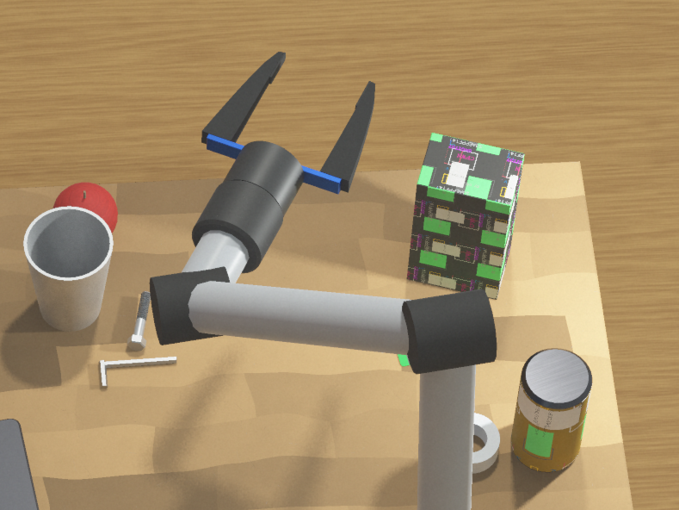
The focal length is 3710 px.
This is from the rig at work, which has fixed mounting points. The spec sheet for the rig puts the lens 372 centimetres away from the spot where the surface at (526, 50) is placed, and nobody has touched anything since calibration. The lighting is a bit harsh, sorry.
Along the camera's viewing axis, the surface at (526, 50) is 372 centimetres out.
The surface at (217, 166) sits 362 centimetres from the camera.
